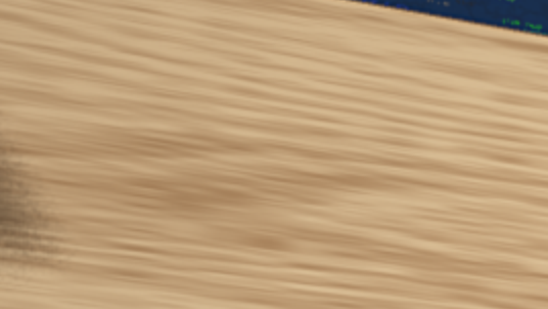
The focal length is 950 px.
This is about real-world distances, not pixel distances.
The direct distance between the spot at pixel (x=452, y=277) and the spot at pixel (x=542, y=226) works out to 0.033 metres.
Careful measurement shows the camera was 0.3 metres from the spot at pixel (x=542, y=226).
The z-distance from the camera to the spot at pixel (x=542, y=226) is 0.3 metres.
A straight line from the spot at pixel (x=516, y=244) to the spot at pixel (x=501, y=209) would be 0.012 metres long.
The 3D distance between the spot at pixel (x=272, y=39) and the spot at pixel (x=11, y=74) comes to 0.082 metres.
